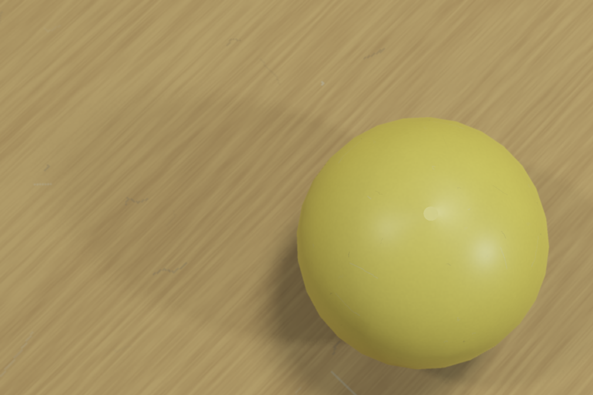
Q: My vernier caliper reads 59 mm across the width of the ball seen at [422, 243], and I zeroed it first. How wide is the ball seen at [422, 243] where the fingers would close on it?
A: 59 mm
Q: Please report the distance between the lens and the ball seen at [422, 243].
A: approximately 226 mm
